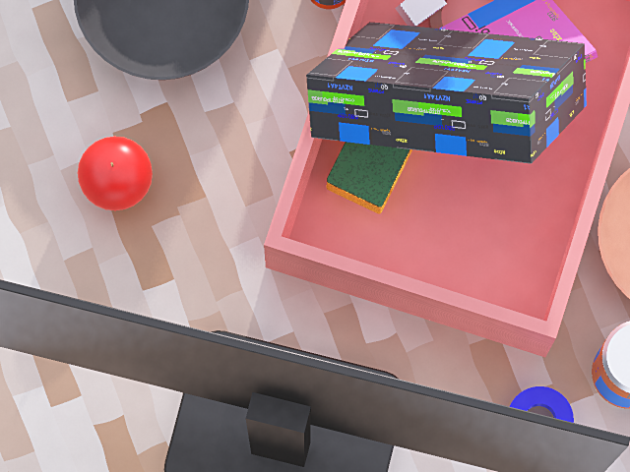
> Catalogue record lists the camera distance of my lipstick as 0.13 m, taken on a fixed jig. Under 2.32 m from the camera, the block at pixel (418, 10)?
No.
